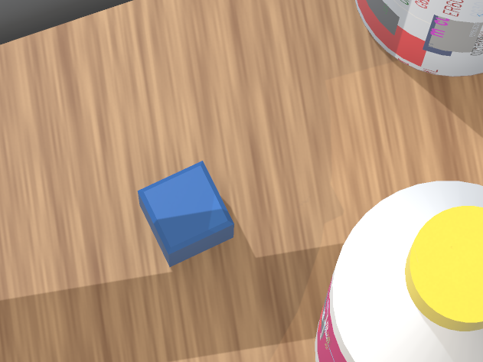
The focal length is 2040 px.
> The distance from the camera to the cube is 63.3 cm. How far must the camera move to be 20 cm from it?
43.3 cm
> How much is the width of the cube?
2.4 cm
